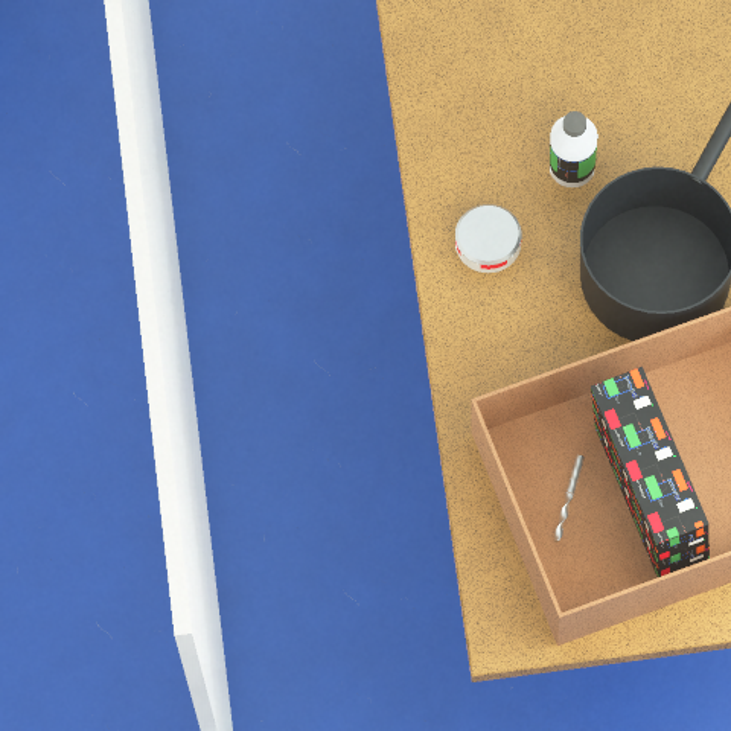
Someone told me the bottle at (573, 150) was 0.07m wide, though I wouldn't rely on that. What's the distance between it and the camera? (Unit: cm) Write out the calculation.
Real size ≈ 5.8 cm
Endpoints: (550, 149), (596, 149)
Size in pixels = 596 - 550 = 46 px
Focal length ≈ 3620 px
Depth = focal length · real size / size in pixels = 3620 · 5.8 / 46 = 456.4 cm
